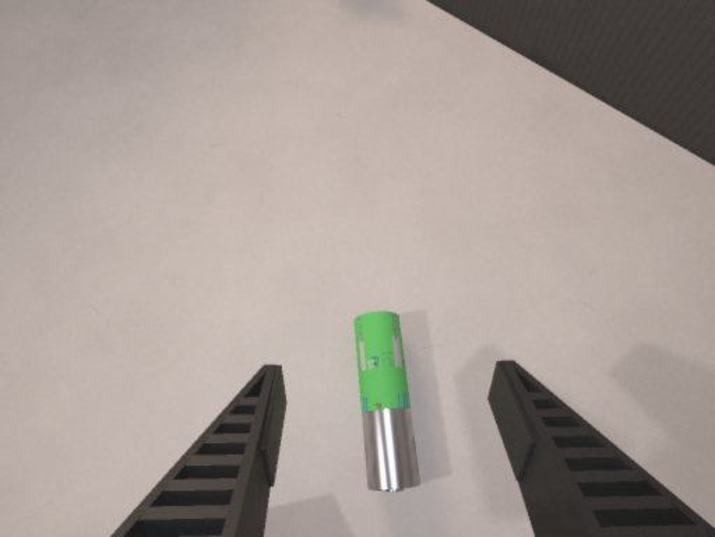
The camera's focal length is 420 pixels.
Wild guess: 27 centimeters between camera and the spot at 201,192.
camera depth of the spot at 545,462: 9.1 centimeters
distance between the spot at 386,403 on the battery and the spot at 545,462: 8.3 centimeters
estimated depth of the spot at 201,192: 24 centimeters
